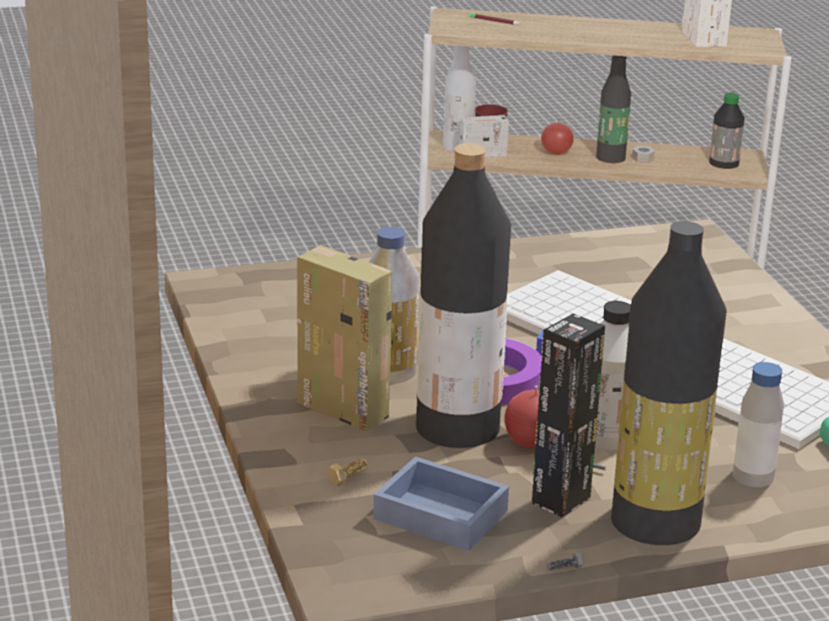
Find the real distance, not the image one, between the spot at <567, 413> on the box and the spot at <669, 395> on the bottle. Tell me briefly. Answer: Roughly 0.4 ft.
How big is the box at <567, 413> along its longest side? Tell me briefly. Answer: It's 0.7 ft long.
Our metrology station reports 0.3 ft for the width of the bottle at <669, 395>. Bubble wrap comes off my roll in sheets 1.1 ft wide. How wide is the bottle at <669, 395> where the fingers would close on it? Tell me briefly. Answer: 0.3 ft wide.
